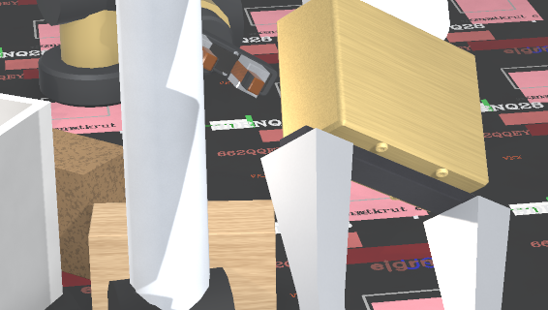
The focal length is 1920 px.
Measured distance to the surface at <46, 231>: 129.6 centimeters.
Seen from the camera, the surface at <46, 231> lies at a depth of 129.6 centimeters.
